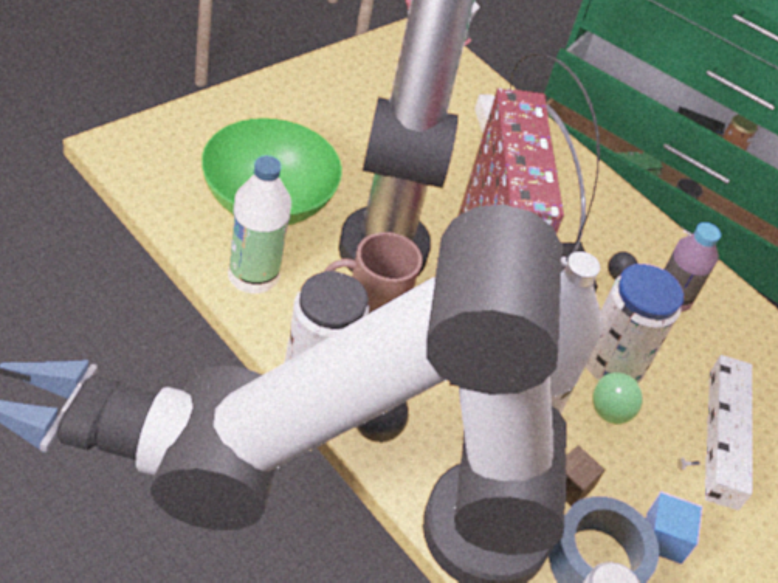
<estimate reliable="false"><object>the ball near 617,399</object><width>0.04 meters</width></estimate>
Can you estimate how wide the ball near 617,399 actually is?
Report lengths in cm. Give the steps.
Distance ≈ 126.9 cm
Edge pixels: (592, 399), (642, 399)
Size in the image = 642 − 592 = 50 px
Focal length ≈ 1080 px
True size = distance × size in the image ÷ focal length = 126.9 × 50 ÷ 1080 = 5.9 cm
